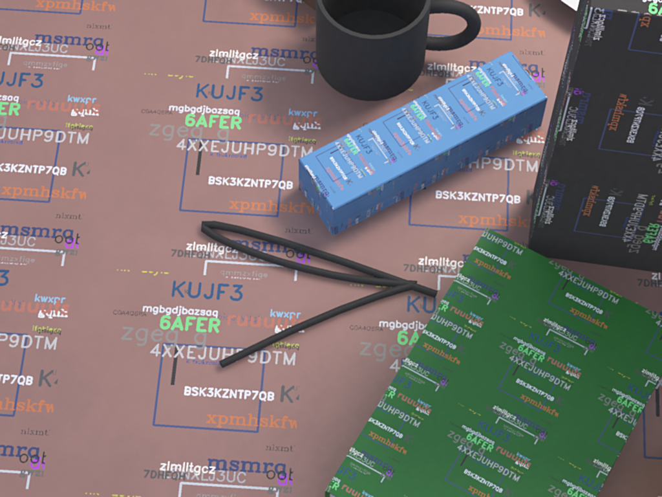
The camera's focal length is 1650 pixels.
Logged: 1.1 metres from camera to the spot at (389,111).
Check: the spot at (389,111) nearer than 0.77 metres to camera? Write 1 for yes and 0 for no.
0

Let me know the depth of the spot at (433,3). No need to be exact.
1.06 metres

